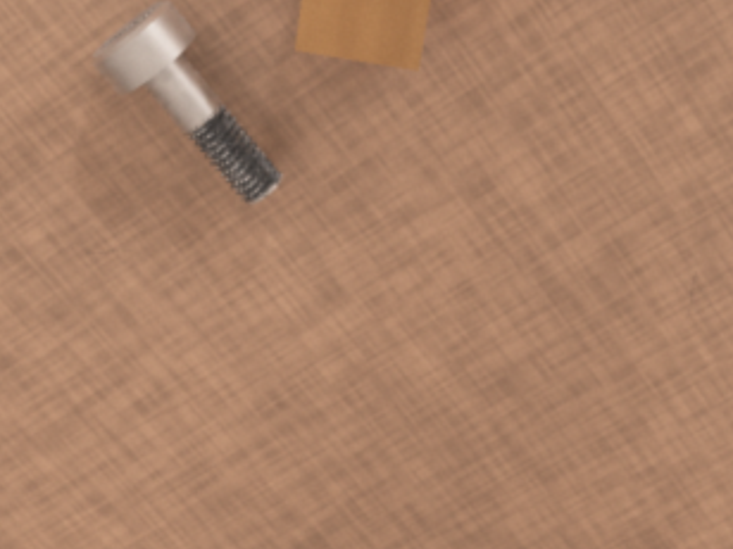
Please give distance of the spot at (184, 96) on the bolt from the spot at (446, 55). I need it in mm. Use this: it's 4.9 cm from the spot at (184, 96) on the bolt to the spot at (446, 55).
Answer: It's 49 millimeters.
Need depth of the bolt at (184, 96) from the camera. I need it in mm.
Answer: 272 millimeters.
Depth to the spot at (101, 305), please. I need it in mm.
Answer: That's 308 millimeters.
